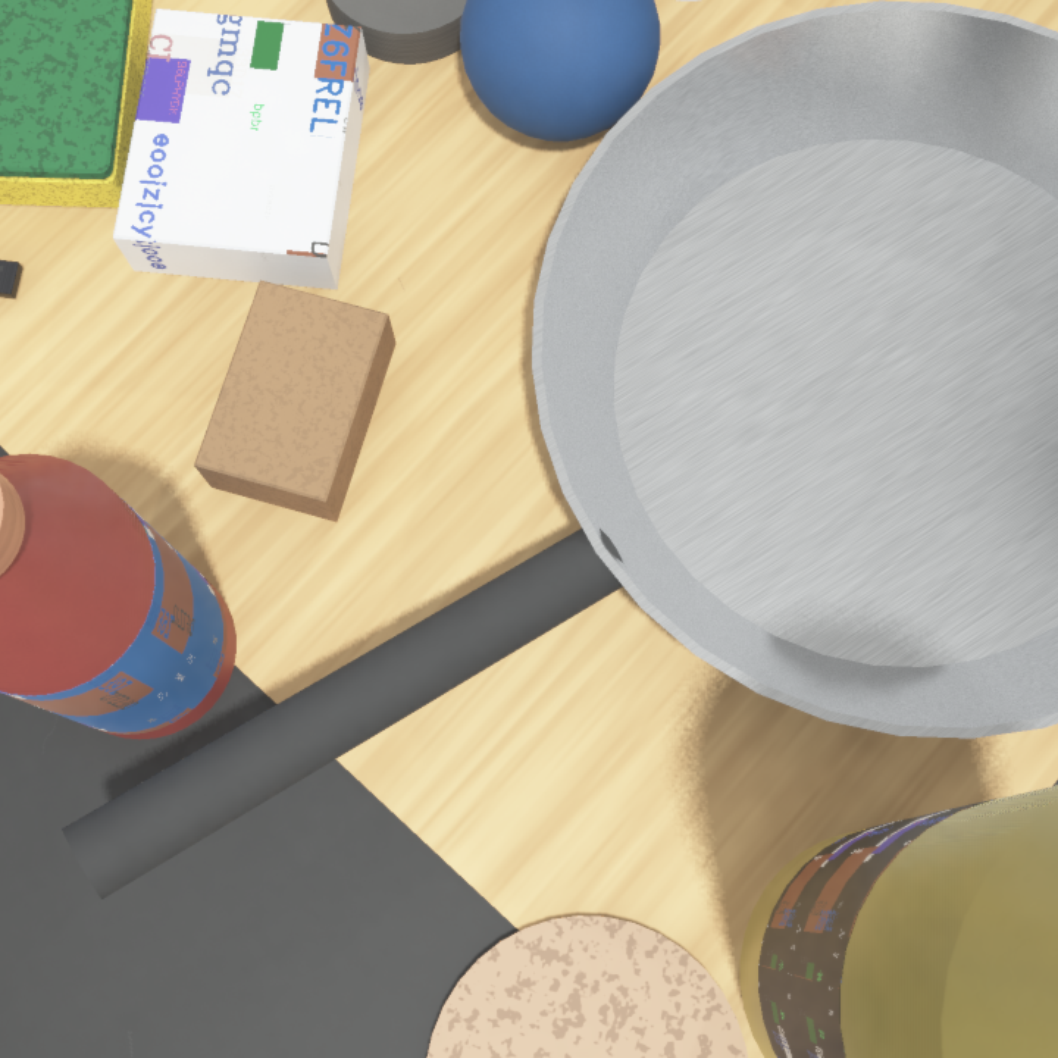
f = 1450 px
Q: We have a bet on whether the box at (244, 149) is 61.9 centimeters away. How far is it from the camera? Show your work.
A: Physical size ≈ 7.4 cm
Endpoints: (133, 132), (355, 164)
Size in the image = √((355 − 133)² + (164 − 132)²) = 224 px
Distance from the camera = focal length × physical size / size in the image = 1450 × 7.4 / 224 = 47.9 cm
